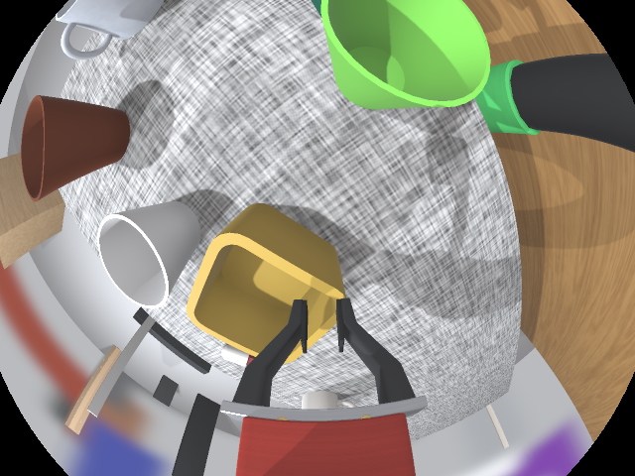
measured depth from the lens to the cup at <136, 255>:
15.7 cm
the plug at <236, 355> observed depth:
25.6 cm
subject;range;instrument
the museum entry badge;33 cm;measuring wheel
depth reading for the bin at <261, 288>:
21.9 cm
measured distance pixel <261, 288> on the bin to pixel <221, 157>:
13.7 cm
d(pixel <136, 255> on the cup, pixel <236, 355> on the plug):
18.9 cm
